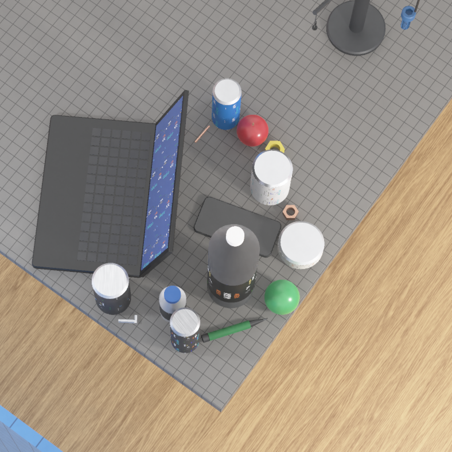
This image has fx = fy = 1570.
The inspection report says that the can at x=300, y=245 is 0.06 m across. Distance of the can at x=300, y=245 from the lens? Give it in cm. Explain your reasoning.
Real size = 6.0 cm (given)
Endpoints: (278, 239), (322, 250)
Size in the image = sqrt((322 - 278)^2 + (250 - 239)^2) = 45 px
Distance from the camera = focal length * real size / size in the image = 1570 * 6.0 / 45 = 209.3 cm
